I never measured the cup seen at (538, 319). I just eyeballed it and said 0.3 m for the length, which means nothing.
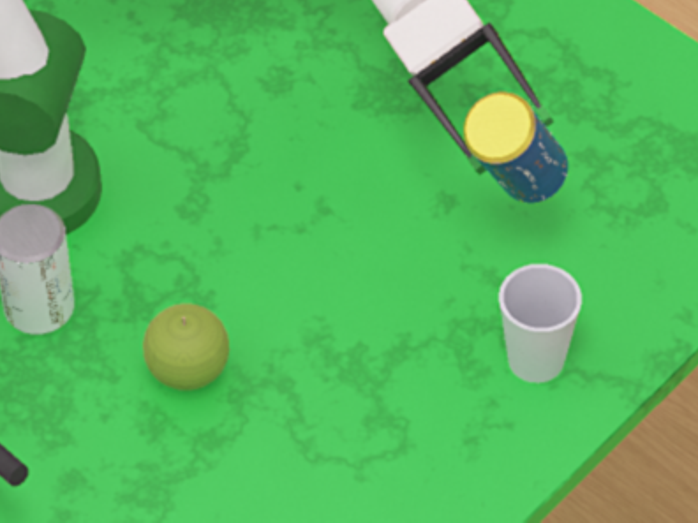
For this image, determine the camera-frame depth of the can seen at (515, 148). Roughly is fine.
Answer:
2.9 m
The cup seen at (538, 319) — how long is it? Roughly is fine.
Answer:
0.1 m
